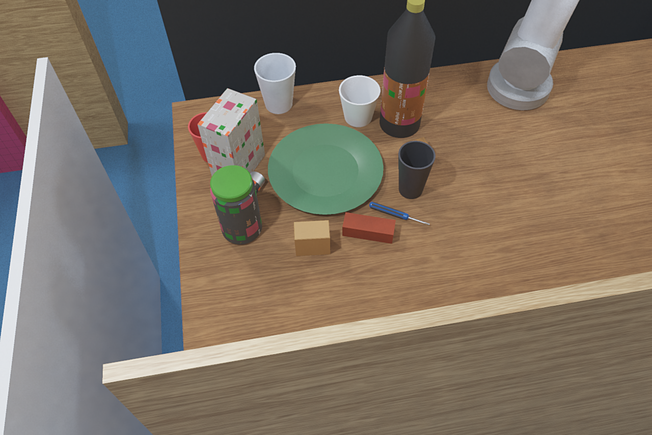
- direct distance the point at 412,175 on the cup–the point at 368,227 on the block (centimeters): 12.6
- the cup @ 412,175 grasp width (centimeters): 5.9
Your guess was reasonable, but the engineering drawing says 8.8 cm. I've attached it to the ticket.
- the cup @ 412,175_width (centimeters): 8.8
